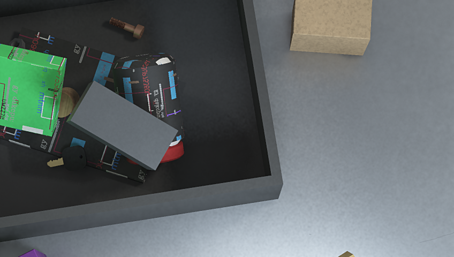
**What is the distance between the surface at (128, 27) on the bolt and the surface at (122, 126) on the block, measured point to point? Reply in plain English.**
Close to 18.7cm.

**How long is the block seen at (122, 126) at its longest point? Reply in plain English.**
I make the block seen at (122, 126) about 9.9cm.

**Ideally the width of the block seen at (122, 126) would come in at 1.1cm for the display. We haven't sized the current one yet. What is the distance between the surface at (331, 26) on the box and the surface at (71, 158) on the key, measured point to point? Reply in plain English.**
Straight line: 31.4cm.

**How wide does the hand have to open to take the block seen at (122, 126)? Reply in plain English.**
Around 4.8cm across.

